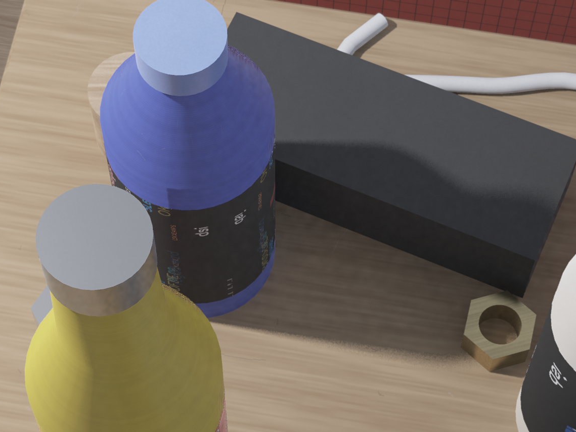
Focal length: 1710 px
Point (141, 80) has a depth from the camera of 56 centimetres.
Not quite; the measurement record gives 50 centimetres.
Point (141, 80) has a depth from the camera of 50 centimetres.
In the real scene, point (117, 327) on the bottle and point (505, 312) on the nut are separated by 23 centimetres, point to point.
